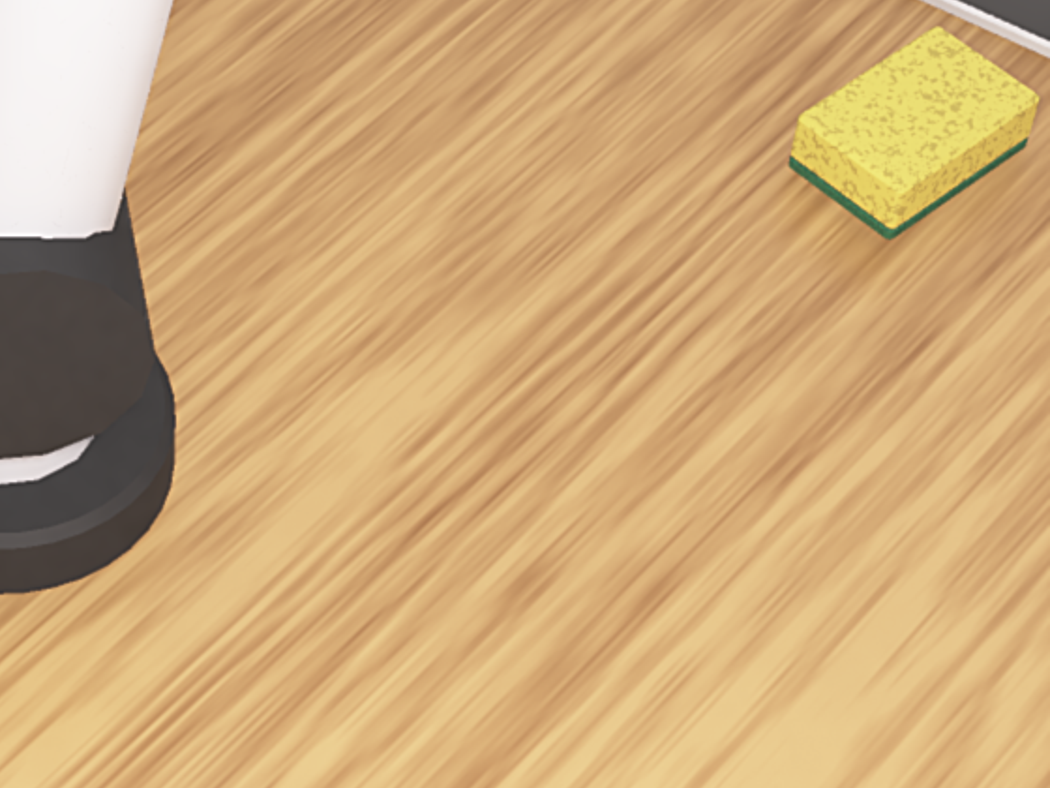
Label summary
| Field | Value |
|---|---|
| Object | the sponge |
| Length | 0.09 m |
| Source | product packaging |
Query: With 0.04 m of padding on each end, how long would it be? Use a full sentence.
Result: That would be 0.17 m.
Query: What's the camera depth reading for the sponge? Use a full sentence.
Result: The distance between the lens and the sponge is 1.33 m.
